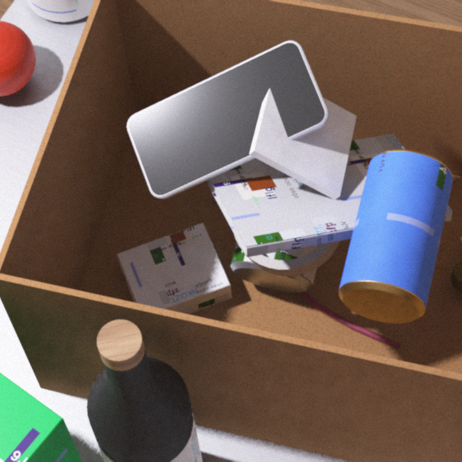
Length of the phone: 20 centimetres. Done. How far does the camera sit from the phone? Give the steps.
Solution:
Real size = 20.0 cm (your figure)
Edges: (138, 160), (314, 79)
Size in the image = √((314 - 138)² + (160 - 79)²) = 194 px
Focal length ≈ 1360 px
Distance from the camera = focal length × real size / size in the image = 1360 × 20.0 / 194 = 140.2 cm
